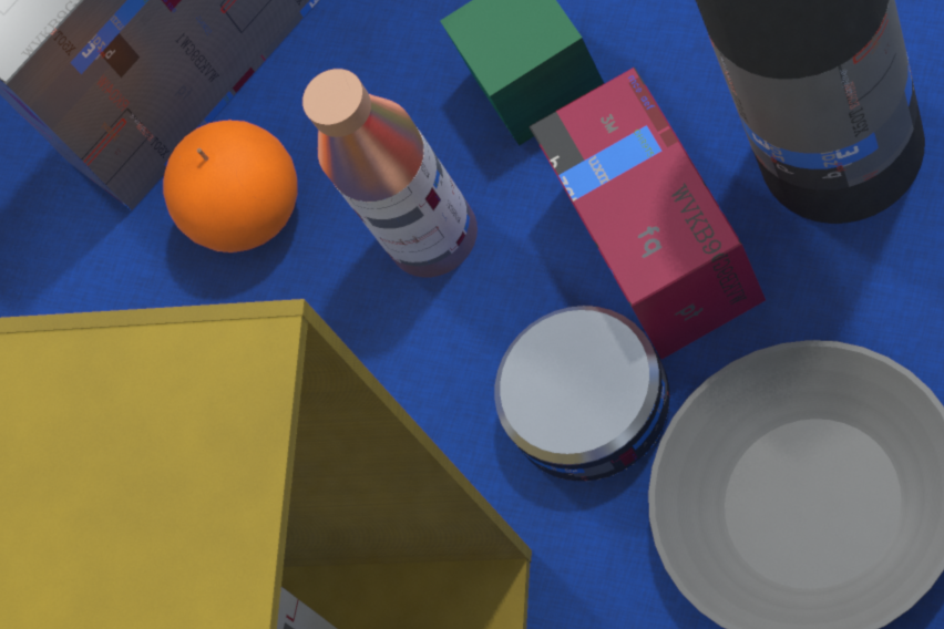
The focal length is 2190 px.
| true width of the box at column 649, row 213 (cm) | 6.1 |
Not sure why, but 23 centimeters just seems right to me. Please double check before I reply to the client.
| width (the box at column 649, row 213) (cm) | 6.1 |
